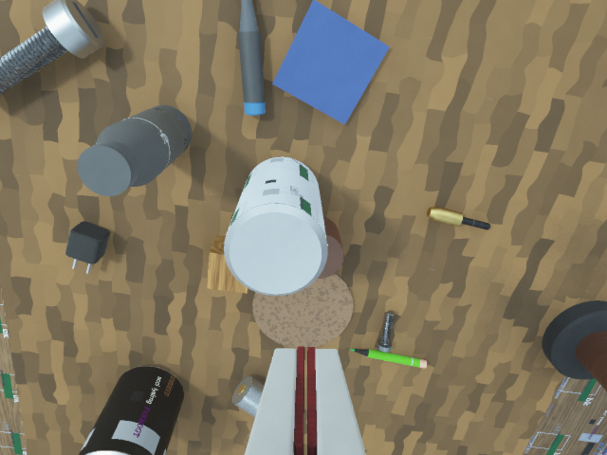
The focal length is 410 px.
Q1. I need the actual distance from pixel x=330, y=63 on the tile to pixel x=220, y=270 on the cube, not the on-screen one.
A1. 20 centimetres.

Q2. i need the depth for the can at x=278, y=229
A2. 25 centimetres.

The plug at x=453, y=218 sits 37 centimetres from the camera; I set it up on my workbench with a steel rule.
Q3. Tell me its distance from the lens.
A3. 37 centimetres.

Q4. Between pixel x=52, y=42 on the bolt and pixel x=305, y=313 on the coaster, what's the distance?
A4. 31 centimetres.

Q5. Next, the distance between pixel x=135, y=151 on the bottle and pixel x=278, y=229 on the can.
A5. 10 centimetres.

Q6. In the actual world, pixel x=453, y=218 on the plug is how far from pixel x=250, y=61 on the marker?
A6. 22 centimetres.

